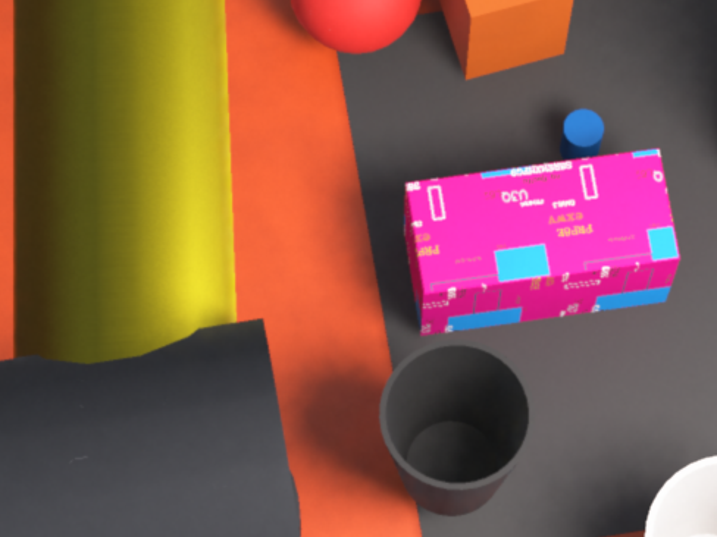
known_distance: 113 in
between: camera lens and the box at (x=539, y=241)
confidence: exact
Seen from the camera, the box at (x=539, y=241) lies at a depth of 113 in.
